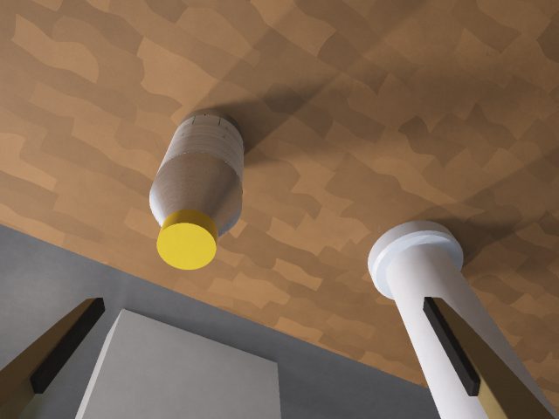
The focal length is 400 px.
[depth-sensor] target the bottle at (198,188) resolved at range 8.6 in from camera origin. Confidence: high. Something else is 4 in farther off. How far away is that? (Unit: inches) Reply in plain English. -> It works out to 12.6 in.
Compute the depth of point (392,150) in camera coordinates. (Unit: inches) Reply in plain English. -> Point (392,150) has a depth from the camera of 13.4 in.
